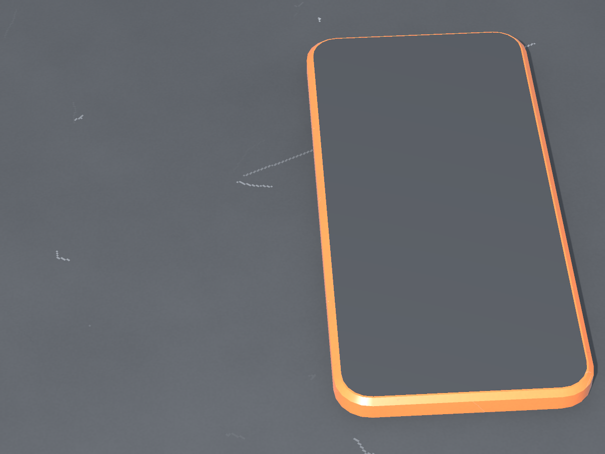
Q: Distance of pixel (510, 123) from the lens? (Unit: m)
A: 0.498
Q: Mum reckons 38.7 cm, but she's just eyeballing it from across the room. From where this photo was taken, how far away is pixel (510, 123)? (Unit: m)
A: 0.498
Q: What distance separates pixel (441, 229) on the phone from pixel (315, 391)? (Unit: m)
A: 0.061
